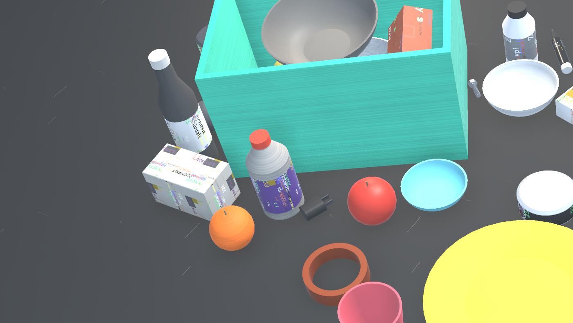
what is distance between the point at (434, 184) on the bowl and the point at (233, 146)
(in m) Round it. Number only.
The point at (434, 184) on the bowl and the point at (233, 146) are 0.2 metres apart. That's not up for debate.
0.2
